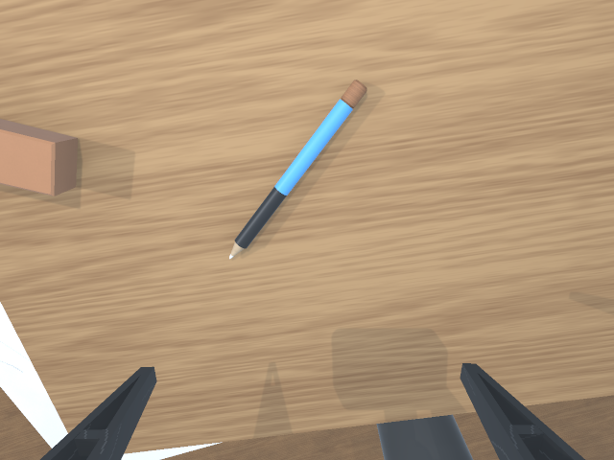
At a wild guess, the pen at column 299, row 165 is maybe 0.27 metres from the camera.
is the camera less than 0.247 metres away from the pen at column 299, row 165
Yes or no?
yes
